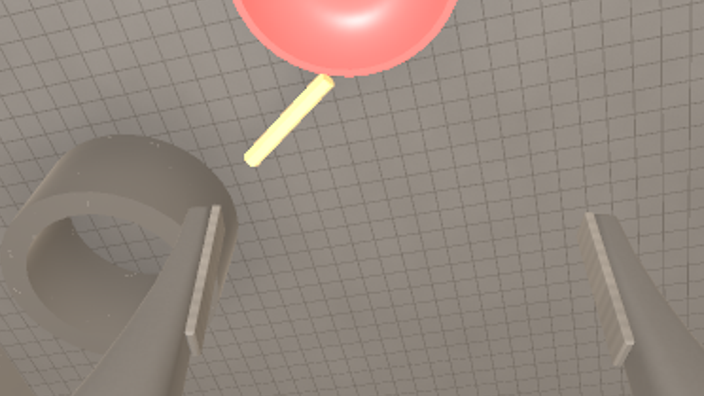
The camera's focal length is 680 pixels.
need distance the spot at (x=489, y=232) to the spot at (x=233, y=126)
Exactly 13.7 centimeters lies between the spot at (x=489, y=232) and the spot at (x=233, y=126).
13.7 centimeters.
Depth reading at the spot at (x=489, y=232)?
Approximately 34.7 centimeters.
